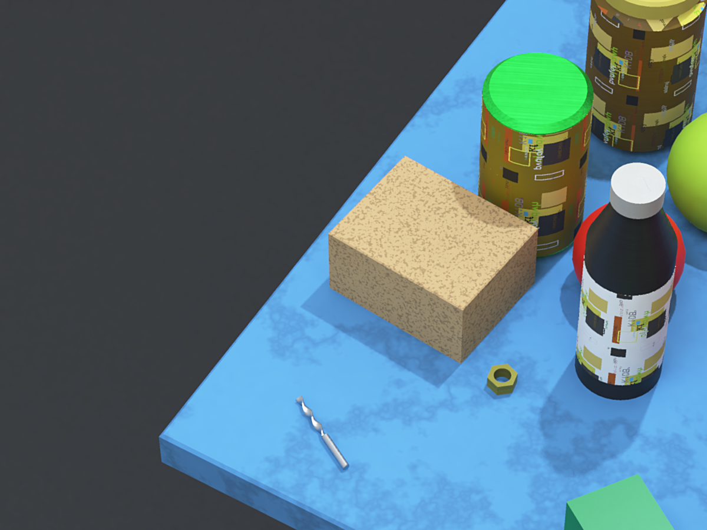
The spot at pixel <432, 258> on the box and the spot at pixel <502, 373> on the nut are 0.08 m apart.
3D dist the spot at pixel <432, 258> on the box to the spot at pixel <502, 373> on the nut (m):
0.08
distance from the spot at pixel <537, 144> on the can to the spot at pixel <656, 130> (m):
0.15
